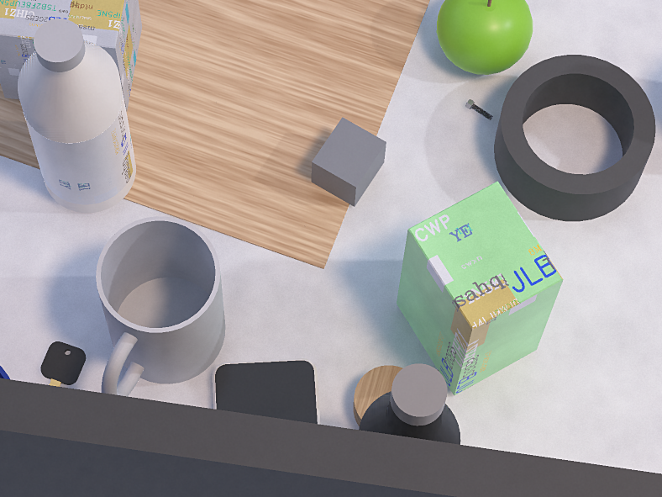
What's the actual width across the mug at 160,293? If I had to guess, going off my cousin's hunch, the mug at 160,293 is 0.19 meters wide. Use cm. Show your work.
Distance ≈ 117.4 cm
Edge pixels: (102, 307), (223, 302)
Apparent size = sqrt((223 - 102)^2 + (307 - 302)^2) = 121 px
Focal length ≈ 1870 px
True size = distance * apparent size / focal length = 117.4 * 121 / 1870 = 7.6 cm
